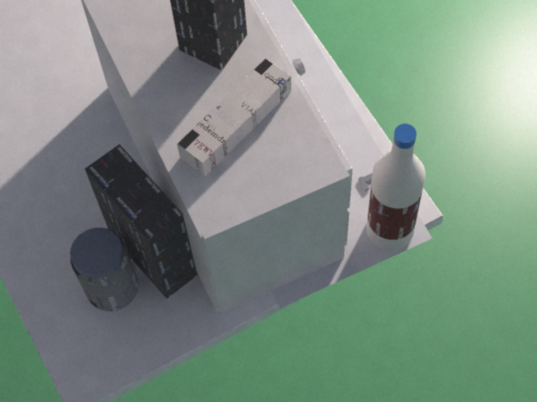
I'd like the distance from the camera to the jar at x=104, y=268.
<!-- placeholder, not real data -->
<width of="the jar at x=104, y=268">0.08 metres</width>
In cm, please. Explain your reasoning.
Physical size ≈ 7.8 cm
Edges: (79, 281), (129, 256)
Size in pixels = sqrt((129 - 79)^2 + (281 - 256)^2) = 56 px
Focal length ≈ 1090 px
Distance from the camera = focal length * physical size / size in pixels = 1090 * 7.8 / 56 = 151.8 cm
